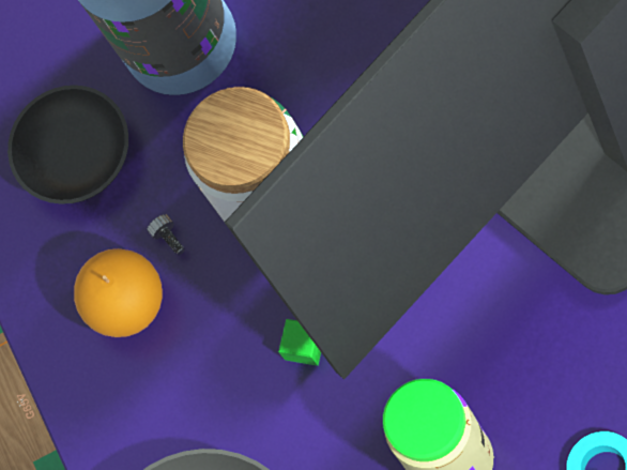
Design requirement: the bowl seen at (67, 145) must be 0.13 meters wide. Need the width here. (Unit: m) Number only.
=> 0.09
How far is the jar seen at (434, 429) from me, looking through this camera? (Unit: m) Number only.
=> 2.37
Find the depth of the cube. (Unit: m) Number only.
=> 2.51
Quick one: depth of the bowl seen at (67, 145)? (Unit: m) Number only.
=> 2.63
